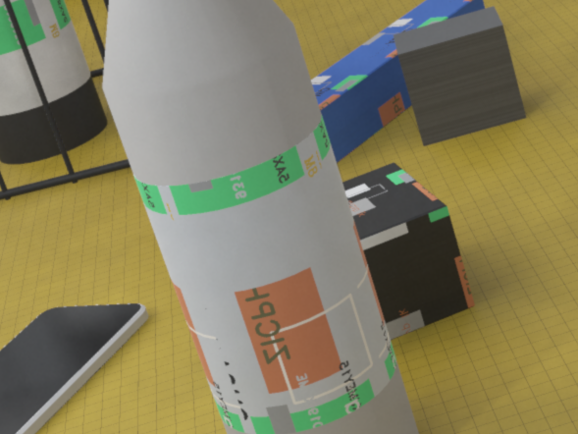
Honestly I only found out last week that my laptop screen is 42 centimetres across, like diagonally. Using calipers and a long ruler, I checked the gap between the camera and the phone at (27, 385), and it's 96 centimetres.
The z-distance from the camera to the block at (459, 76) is 114 centimetres.
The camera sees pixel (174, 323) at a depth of 100 centimetres.
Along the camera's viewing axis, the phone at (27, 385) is 96 centimetres out.
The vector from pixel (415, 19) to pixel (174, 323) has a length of 42 centimetres.
